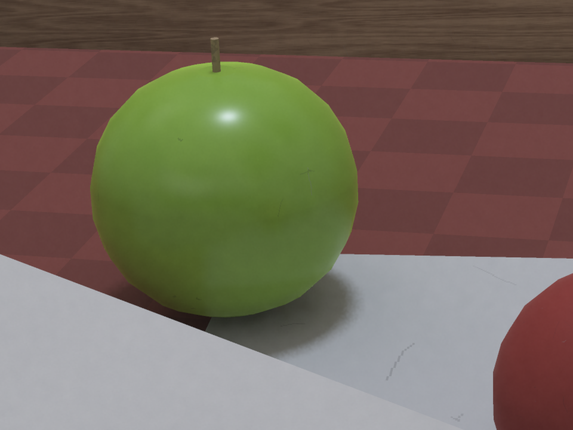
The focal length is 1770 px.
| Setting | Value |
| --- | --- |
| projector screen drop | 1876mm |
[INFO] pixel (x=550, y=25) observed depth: 3156mm
